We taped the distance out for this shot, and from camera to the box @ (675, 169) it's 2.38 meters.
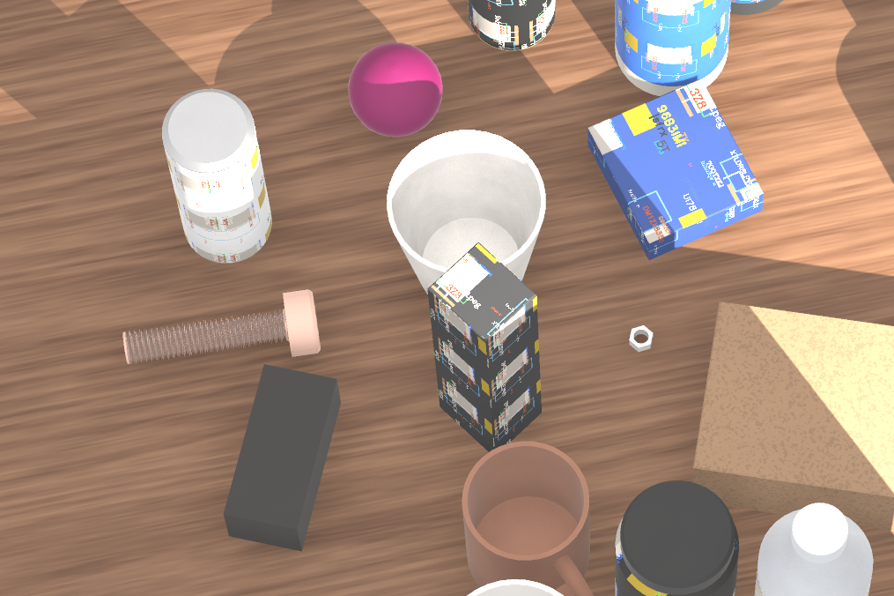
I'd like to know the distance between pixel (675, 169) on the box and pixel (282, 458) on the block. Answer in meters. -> 0.29 meters
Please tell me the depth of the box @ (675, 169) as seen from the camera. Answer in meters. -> 2.38 meters
